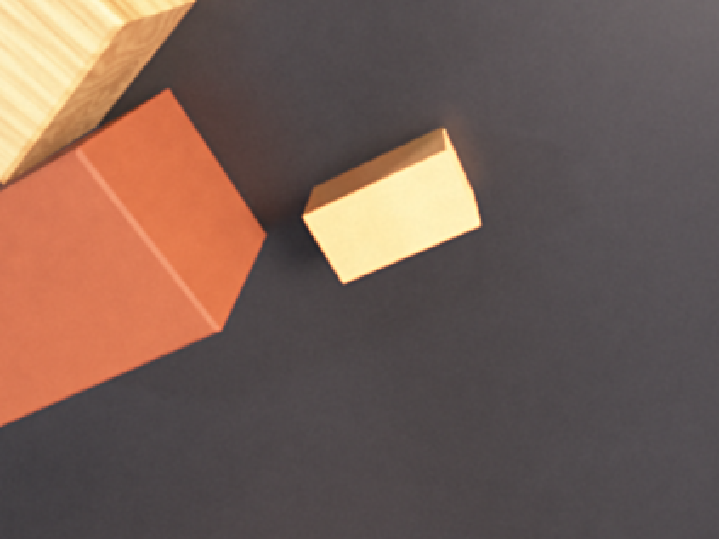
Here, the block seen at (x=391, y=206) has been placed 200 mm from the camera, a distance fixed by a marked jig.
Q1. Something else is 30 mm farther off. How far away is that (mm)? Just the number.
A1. 230

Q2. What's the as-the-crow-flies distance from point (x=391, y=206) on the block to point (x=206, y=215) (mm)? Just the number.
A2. 60

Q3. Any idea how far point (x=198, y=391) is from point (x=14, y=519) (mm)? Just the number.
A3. 148

